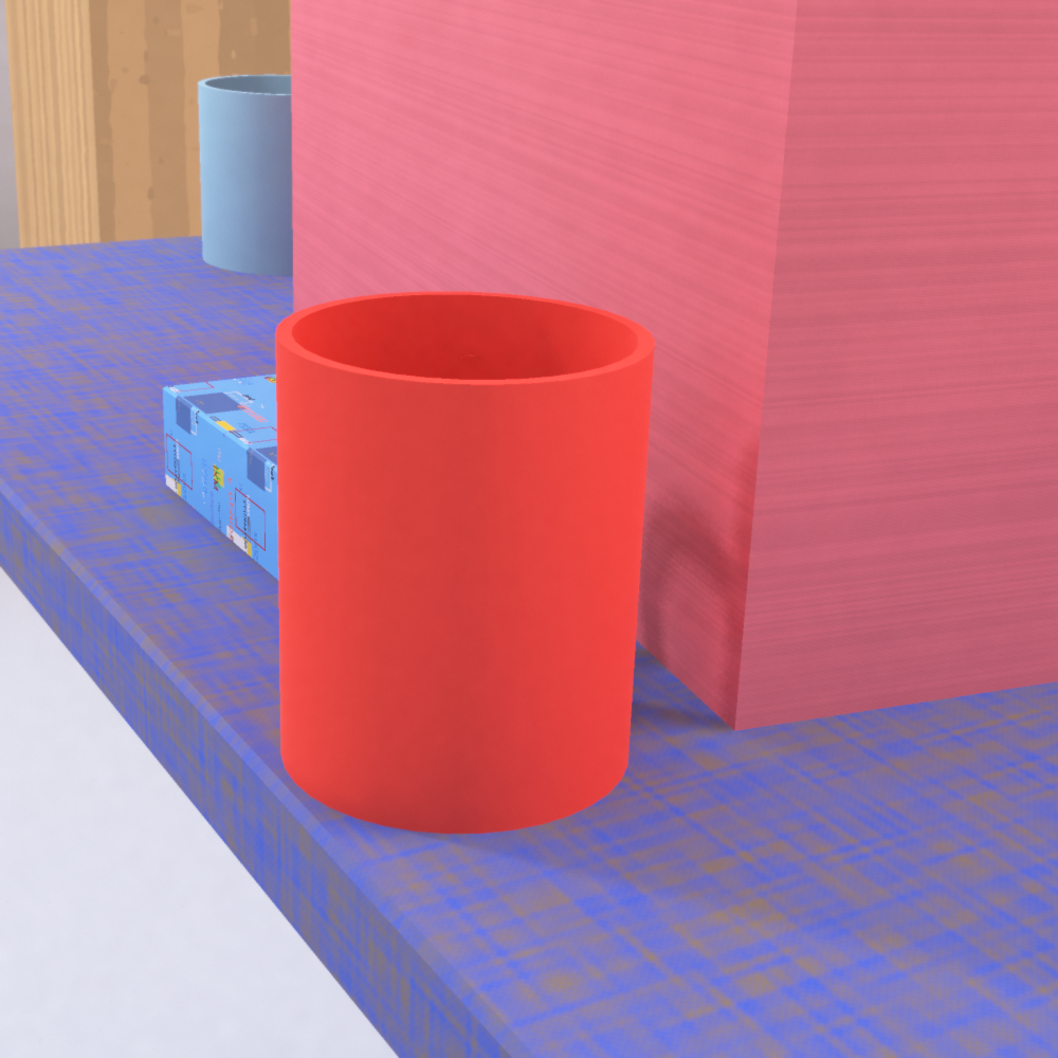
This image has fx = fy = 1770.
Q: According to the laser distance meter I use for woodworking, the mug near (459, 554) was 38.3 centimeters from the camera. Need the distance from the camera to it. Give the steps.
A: Depth = 38.3 cm, as given
There's nothing to calculate: the depth is 38.3 cm.
